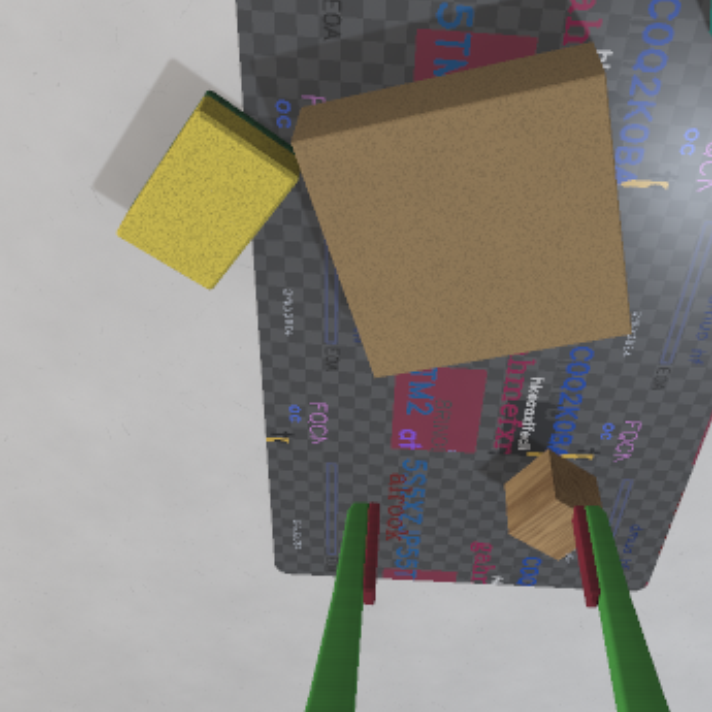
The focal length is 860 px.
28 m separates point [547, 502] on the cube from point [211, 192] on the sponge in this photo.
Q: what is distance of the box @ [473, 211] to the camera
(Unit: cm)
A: approximately 40.4 centimetres
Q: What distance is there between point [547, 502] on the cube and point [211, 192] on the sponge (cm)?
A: Roughly 27.6 centimetres. The 28 m figure must have the wrong number or unit.
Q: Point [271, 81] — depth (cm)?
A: approximately 41.4 centimetres
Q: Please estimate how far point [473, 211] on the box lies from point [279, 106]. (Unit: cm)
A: approximately 10.8 centimetres
